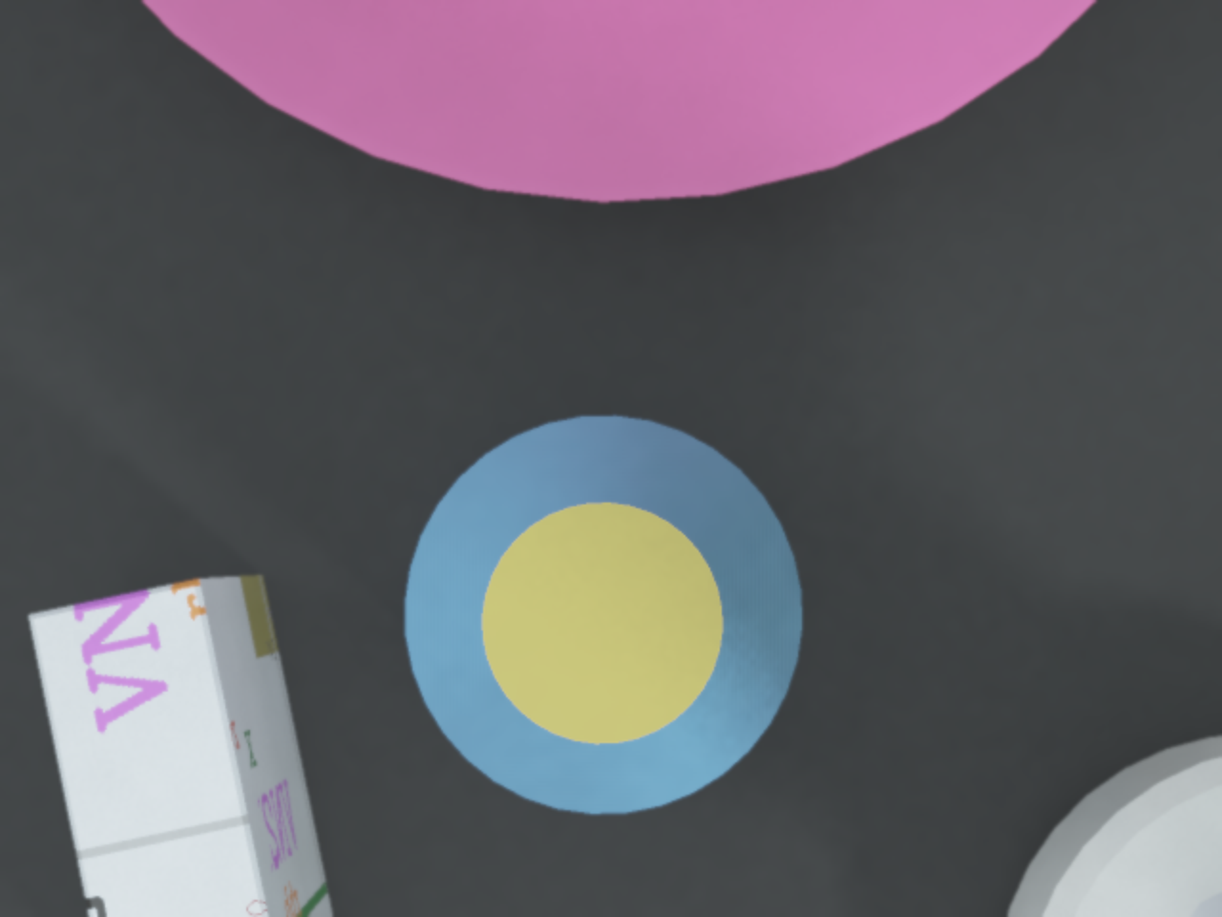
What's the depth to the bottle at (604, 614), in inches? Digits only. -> 11.9
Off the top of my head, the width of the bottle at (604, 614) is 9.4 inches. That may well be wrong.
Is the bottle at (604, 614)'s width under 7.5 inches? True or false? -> true
